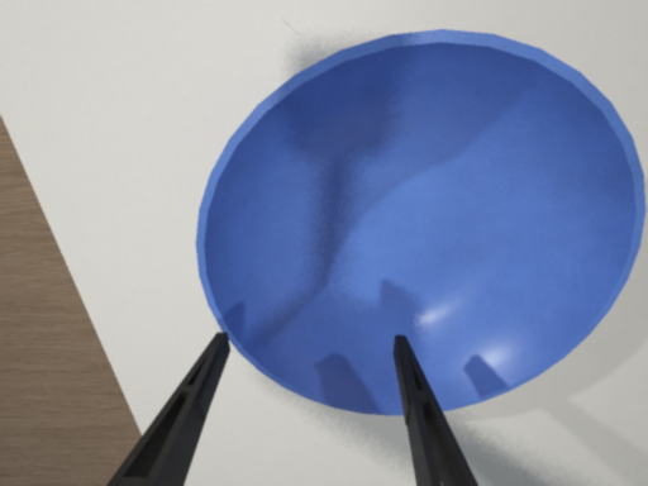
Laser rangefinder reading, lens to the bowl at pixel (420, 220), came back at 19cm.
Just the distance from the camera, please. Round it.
19cm
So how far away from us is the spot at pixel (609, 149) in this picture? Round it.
13cm
